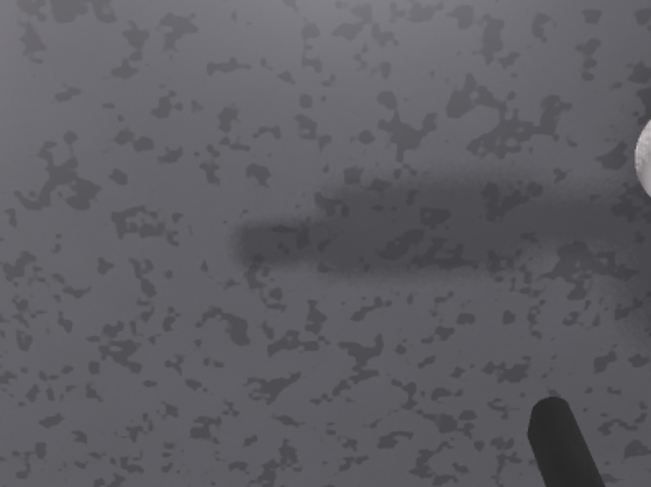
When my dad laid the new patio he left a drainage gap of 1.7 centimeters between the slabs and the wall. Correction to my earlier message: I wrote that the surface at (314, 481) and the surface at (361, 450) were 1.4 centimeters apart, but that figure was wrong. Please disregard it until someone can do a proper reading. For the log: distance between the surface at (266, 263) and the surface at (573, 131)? approx. 6.8 centimeters
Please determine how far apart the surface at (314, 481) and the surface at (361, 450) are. approx. 1.6 centimeters
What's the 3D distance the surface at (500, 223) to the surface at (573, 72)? approx. 3.5 centimeters
